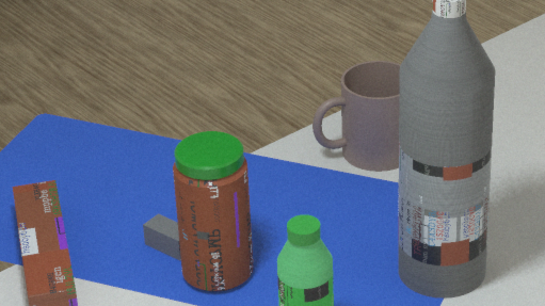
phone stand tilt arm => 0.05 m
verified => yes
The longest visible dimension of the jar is 0.16 m.
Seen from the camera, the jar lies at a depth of 1.42 m.
